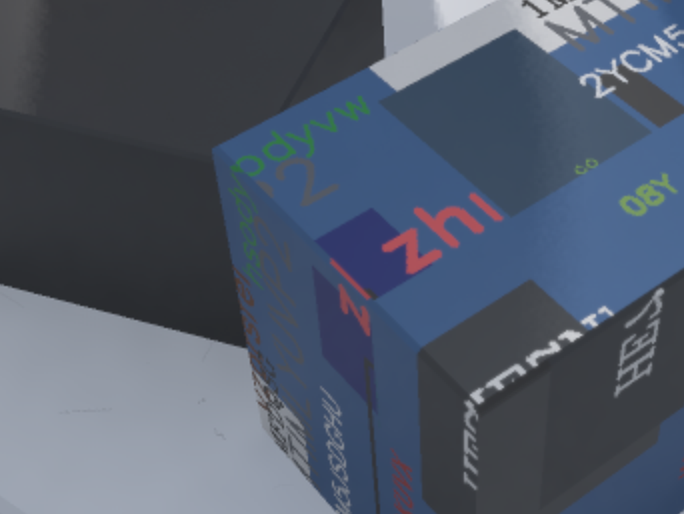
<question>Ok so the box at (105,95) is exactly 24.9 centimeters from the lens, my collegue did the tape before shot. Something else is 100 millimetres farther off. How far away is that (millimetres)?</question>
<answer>349 millimetres</answer>
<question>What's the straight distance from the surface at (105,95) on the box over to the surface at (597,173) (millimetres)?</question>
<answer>93 millimetres</answer>
